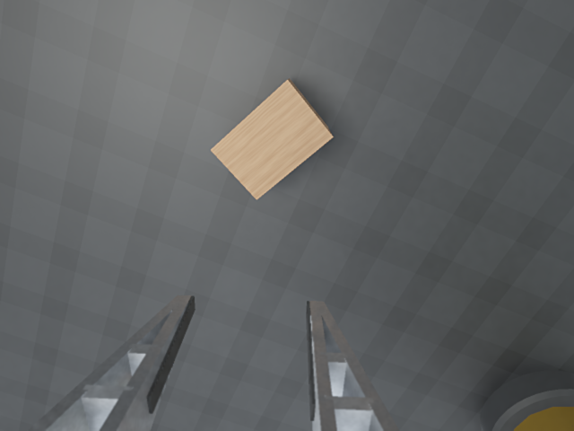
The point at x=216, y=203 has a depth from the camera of 0.227 m.
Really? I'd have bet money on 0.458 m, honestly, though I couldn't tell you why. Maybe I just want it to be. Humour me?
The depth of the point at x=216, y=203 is 0.227 m.
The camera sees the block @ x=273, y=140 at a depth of 0.176 m.
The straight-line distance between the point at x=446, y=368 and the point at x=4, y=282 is 0.327 m.
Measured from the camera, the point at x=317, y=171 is 0.217 m away.
